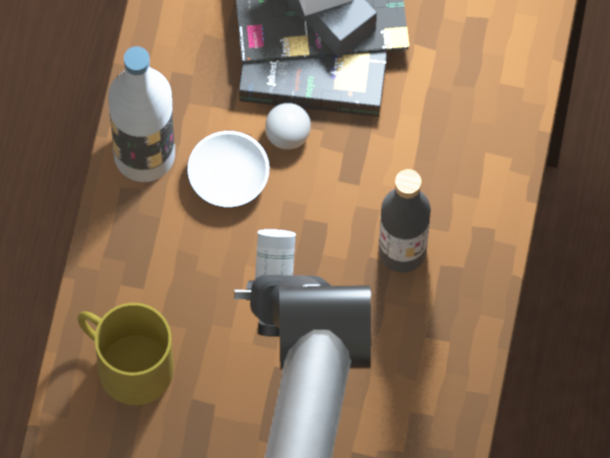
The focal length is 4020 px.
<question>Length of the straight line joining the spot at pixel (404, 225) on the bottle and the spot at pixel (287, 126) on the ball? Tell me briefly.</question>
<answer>About 0.24 meters apart.</answer>
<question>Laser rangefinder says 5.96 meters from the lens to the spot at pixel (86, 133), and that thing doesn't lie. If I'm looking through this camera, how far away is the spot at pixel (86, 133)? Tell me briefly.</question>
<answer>The stated value is 5.96 meters.</answer>
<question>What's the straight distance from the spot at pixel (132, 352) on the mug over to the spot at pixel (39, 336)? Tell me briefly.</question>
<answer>It comes to 0.95 meters.</answer>
